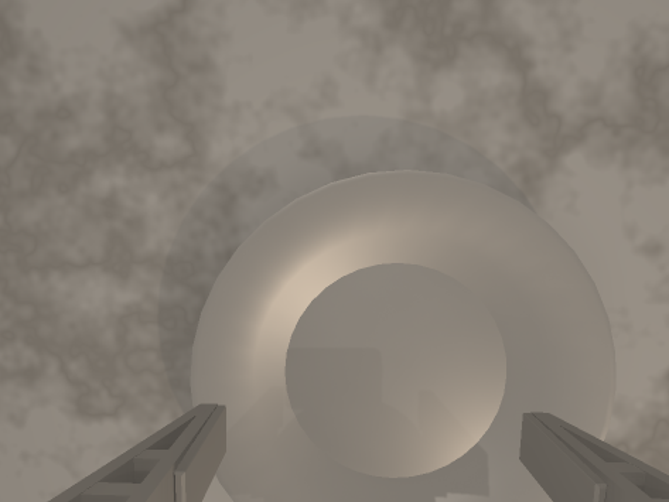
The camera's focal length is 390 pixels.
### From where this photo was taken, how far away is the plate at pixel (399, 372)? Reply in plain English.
In camera coordinates, the plate at pixel (399, 372) has a depth of 8.2 inches.

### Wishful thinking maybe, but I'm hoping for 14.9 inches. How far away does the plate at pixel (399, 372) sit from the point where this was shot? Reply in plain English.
Along the camera's viewing axis, the plate at pixel (399, 372) is 8.2 inches out.

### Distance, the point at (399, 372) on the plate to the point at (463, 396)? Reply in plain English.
From the point at (399, 372) on the plate to the point at (463, 396) it is 1.5 inches.

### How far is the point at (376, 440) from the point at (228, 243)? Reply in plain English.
A string stretched from the point at (376, 440) to the point at (228, 243) would measure 5.3 inches.

